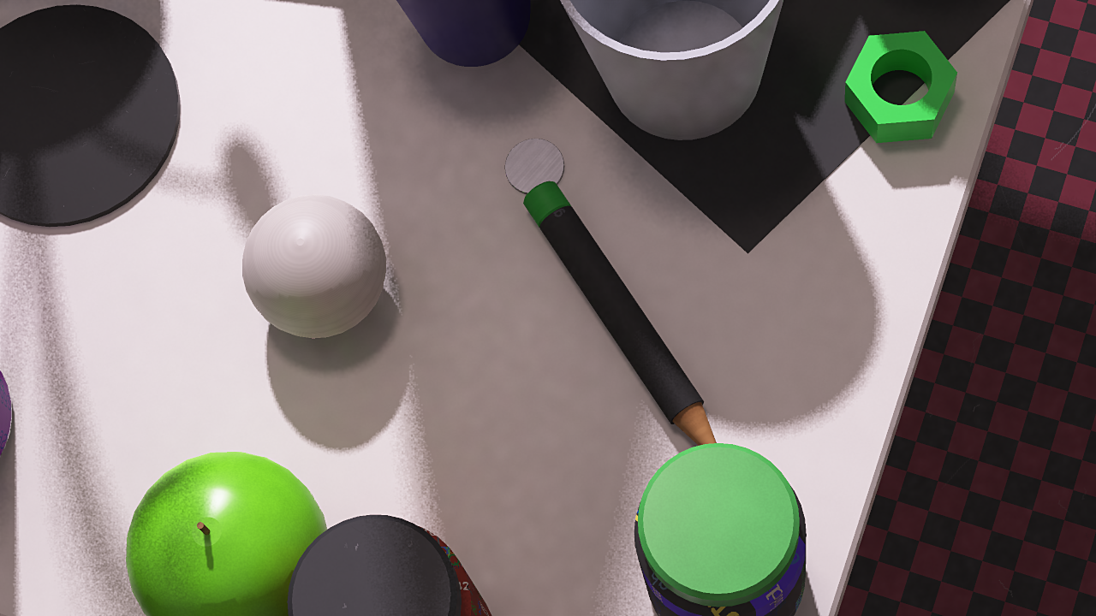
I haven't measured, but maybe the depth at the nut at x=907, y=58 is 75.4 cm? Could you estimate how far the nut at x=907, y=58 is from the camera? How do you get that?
True size ≈ 4.3 cm
Endpoints: (845, 91), (954, 82)
Size in the image = √((954 − 845)² + (91 − 82)²) = 109 px
Focal length ≈ 2400 px
Depth = focal length × true size / size in the image = 2400 × 4.3 / 109 = 94.7 cm
